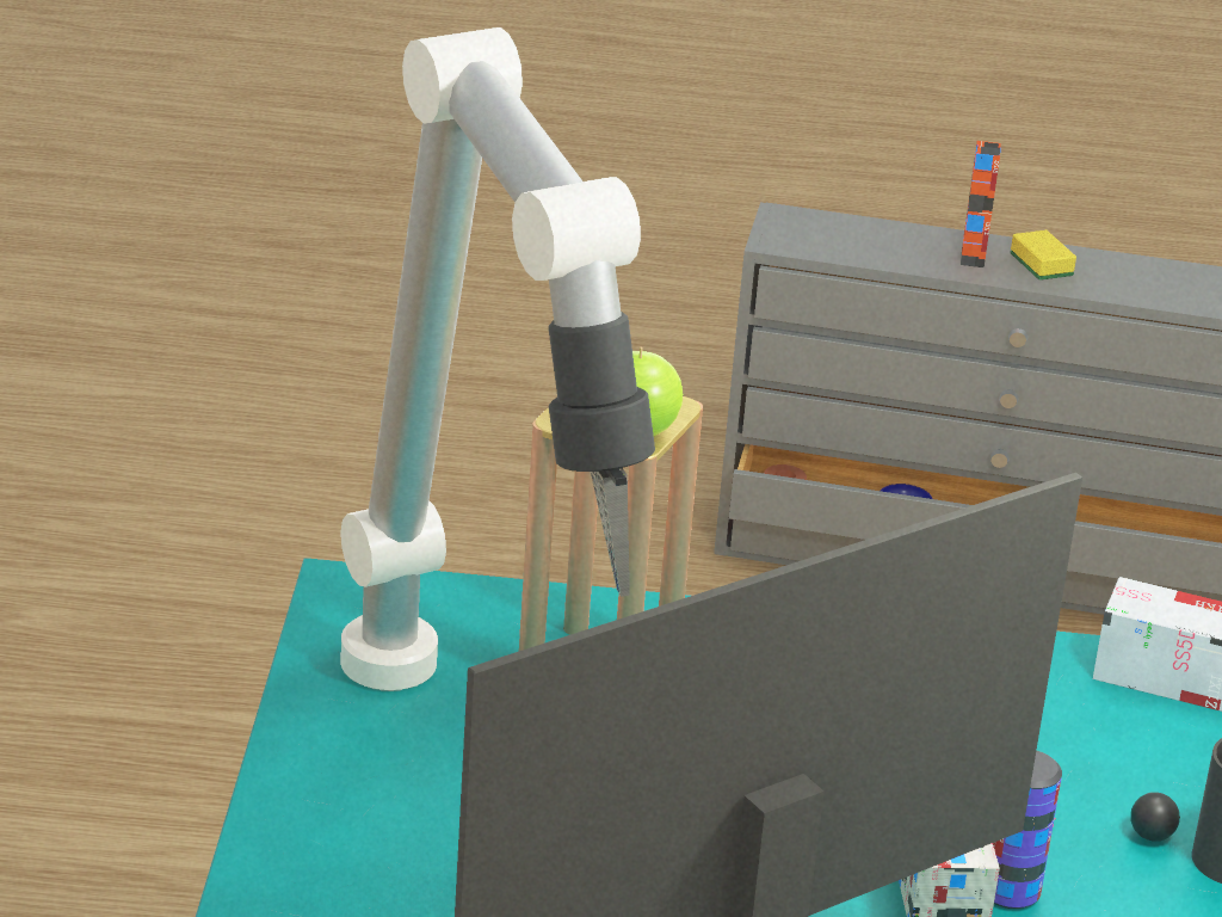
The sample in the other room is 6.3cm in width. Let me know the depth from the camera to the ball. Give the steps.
Physical size ≈ 4.2 cm
Edges: (1137, 799), (1172, 834)
Size in the image = √((1172 − 1137)² + (834 − 799)²) = 49 px
Focal length ≈ 3070 px
Distance = focal length × physical size ÷ size in the image = 3070 × 4.2 ÷ 49 = 263.1 cm
